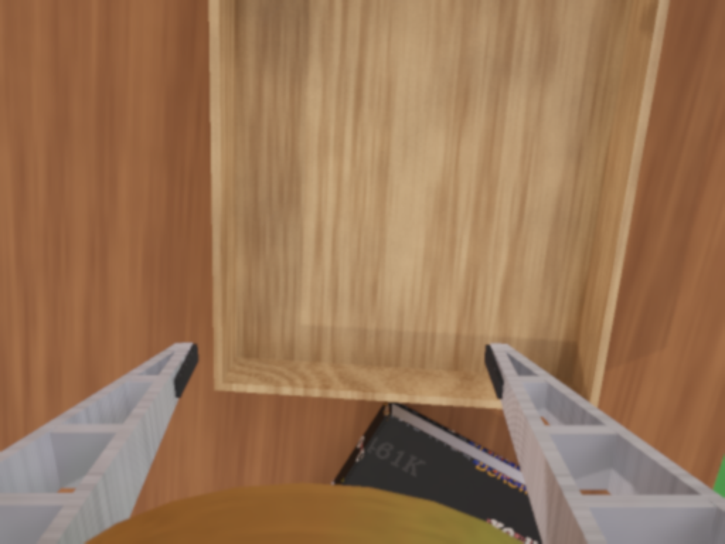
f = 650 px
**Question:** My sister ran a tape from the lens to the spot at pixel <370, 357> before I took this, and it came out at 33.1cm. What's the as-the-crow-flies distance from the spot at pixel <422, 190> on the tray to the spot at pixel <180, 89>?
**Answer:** 12.1cm.

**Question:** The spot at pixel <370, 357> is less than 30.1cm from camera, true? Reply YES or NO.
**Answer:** NO.

